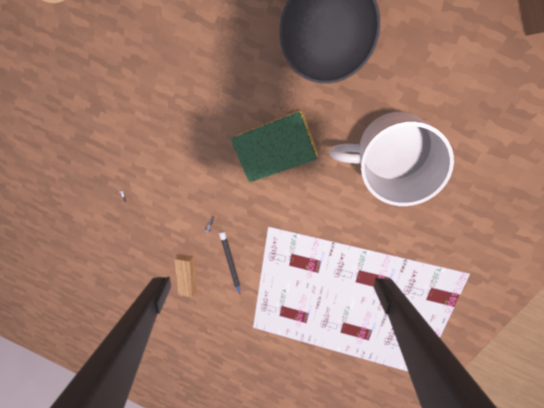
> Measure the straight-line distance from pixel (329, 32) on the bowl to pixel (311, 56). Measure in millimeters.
About 32 mm.
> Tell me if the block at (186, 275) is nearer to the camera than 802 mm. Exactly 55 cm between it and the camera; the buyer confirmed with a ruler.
Yes.
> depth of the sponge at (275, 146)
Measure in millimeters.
About 420 mm.
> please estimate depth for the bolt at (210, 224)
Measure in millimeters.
About 511 mm.
